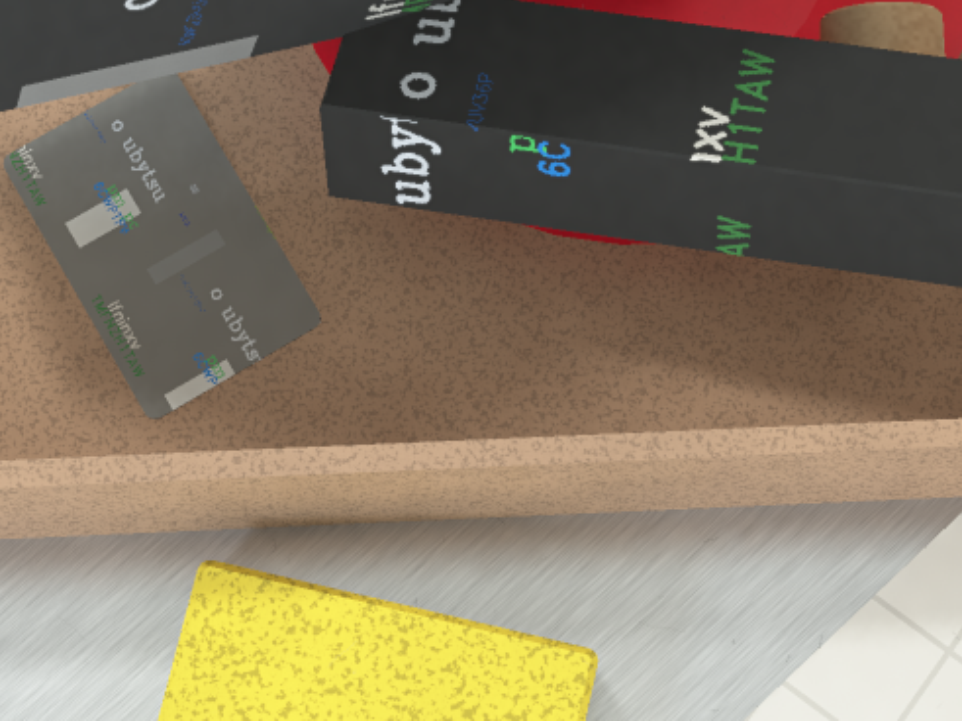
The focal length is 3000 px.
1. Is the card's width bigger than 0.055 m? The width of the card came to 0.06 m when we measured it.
Yes
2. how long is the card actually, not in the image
Approx. 0.097 m
